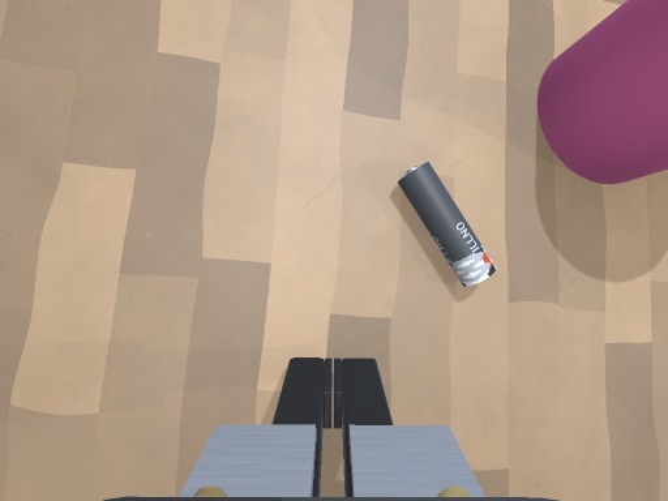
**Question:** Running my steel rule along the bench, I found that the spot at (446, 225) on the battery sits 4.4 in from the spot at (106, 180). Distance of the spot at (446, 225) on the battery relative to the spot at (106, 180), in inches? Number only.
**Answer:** 4.4

